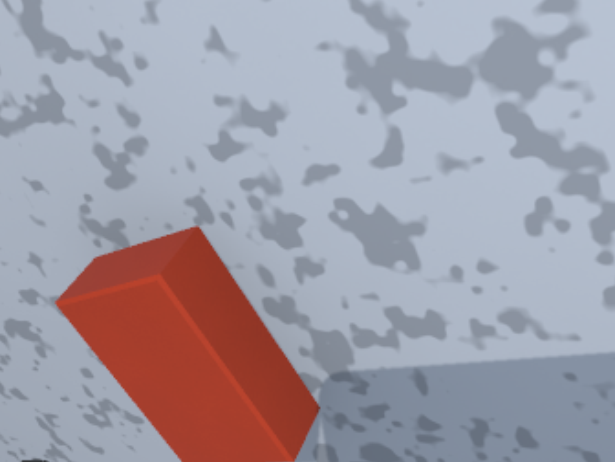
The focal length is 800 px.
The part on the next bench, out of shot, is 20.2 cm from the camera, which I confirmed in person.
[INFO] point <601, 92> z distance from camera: 11.6 cm
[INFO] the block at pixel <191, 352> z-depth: 15.7 cm
